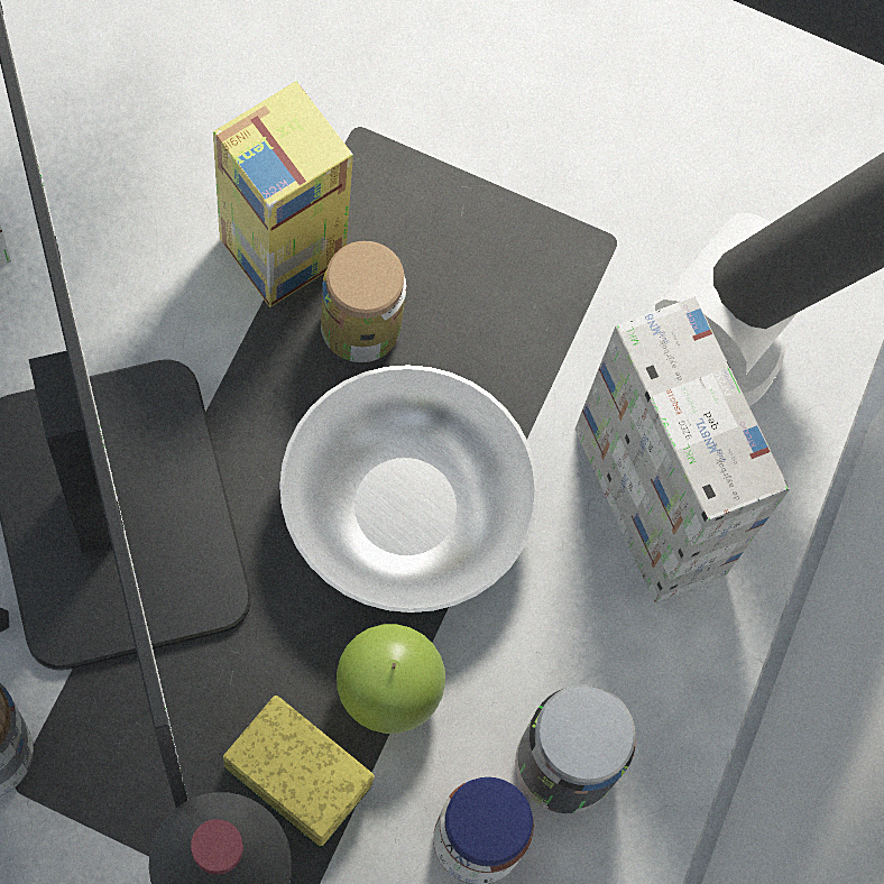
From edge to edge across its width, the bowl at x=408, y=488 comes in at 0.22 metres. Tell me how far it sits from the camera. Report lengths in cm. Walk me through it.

Actual span = 22.0 cm (your figure)
Edge pixels: (281, 489), (537, 489)
Apparent span = 537 - 281 = 256 px
Focal length ≈ 2210 px
Distance = focal length × actual span / apparent span = 2210 × 22.0 / 256 = 189.9 cm
